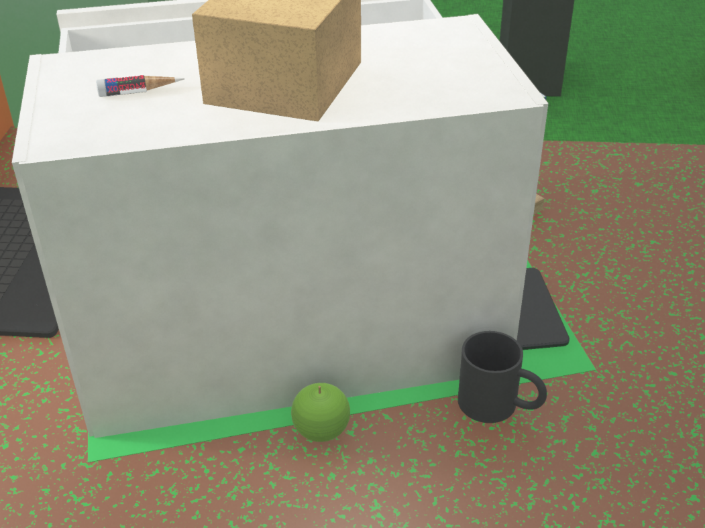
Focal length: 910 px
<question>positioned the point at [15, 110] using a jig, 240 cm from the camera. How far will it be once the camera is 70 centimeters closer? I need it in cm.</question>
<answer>170</answer>
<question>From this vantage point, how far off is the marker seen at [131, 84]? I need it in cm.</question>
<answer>93.6</answer>
